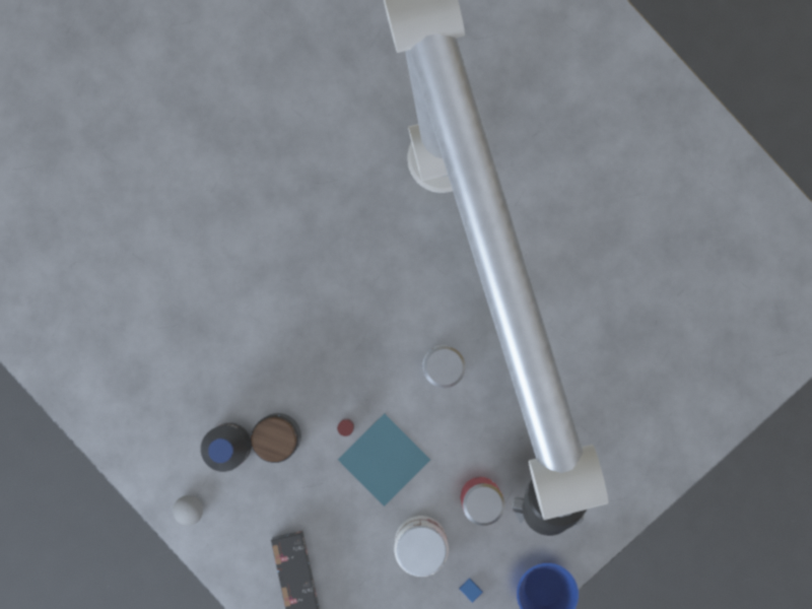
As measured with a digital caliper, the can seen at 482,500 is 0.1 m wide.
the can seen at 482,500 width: 0.1 m
